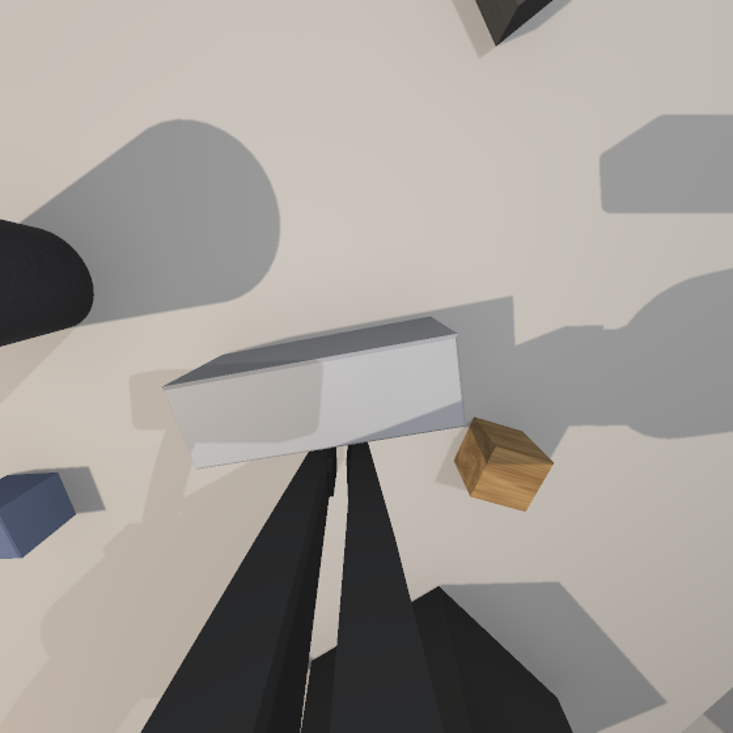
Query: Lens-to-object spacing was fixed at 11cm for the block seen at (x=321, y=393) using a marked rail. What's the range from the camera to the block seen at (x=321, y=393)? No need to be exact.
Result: Seen from the camera, the block seen at (x=321, y=393) lies at a depth of 11cm.
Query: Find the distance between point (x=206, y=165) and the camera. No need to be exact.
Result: The z-distance from the camera to point (x=206, y=165) is 13cm.
